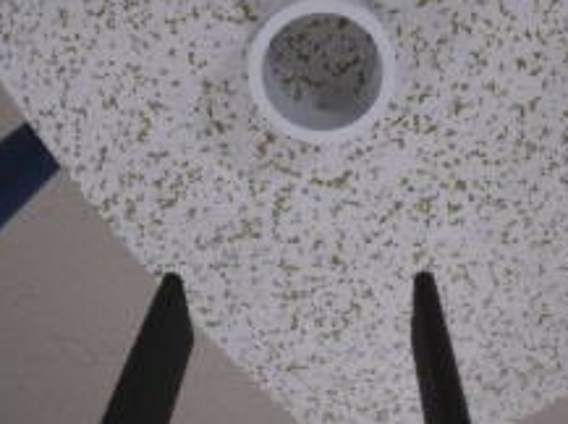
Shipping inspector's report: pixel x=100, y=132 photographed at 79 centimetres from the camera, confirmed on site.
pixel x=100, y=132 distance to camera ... 79 centimetres.
